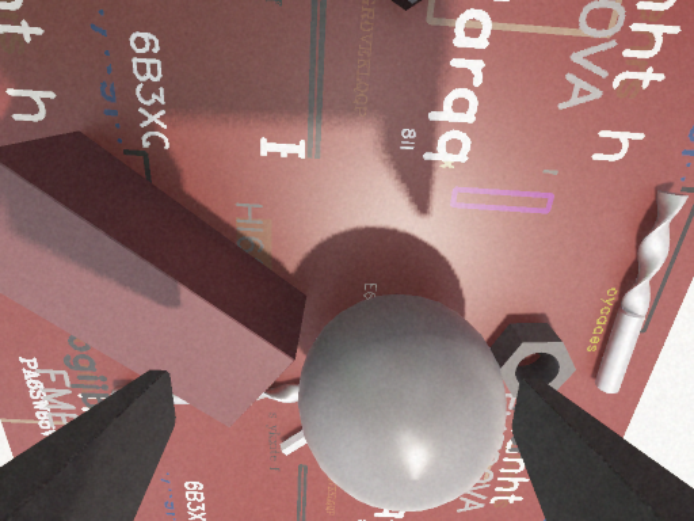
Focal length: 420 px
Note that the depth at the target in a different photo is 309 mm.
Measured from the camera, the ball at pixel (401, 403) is 108 mm away.
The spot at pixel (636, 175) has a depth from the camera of 144 mm.
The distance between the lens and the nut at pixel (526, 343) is 155 mm.
